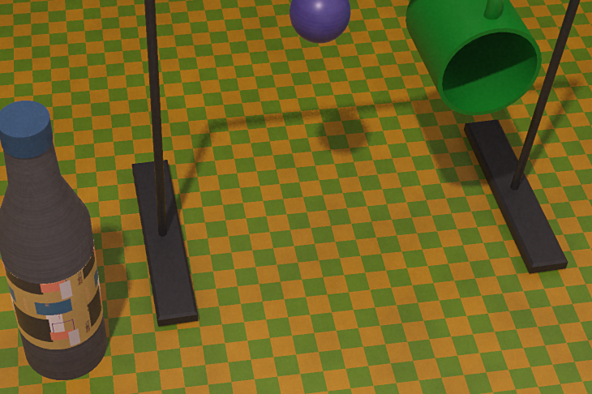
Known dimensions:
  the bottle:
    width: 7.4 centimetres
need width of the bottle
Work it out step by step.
True size ≈ 7.4 cm (from the question)
There's nothing to calculate: the width is 7.4 cm.
